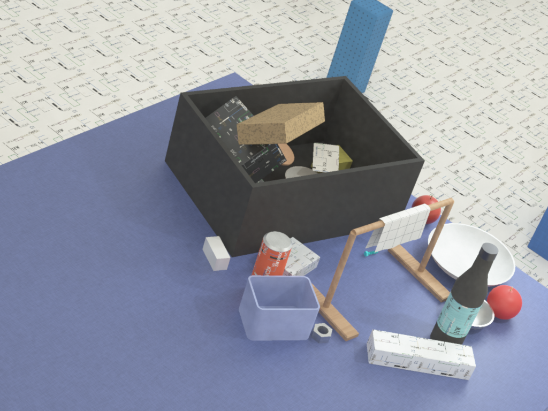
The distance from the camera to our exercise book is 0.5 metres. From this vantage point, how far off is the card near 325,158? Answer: 2.32 metres
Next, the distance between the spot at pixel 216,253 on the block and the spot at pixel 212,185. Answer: 0.15 metres
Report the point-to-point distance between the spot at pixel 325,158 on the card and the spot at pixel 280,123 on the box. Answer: 0.31 metres
